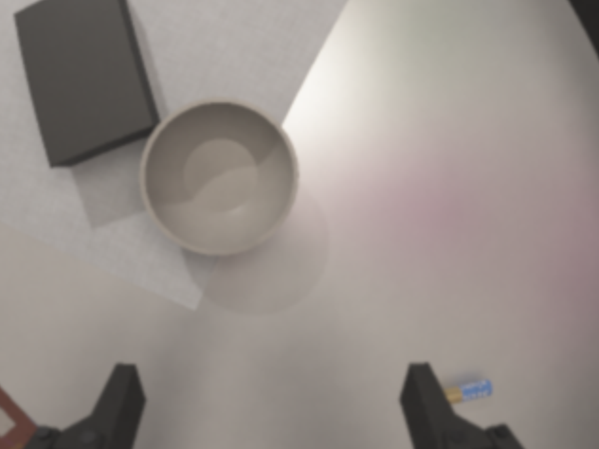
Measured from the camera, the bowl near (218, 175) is 9.9 inches away.
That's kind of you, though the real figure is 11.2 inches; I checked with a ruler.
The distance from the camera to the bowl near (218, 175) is 11.2 inches.
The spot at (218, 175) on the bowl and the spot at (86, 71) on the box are 4.6 inches apart.
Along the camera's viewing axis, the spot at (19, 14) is 8.4 inches out.
